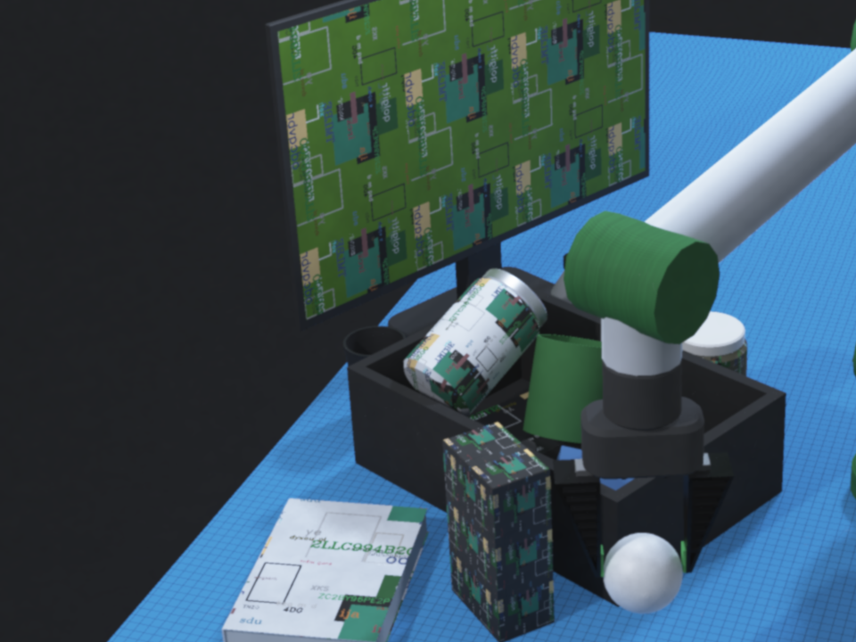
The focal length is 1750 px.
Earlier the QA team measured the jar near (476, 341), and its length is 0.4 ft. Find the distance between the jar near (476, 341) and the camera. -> 4.7 ft
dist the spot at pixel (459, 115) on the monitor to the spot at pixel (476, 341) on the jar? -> 0.9 ft
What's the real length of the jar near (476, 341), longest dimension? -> 0.4 ft
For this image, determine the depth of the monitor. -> 5.3 ft
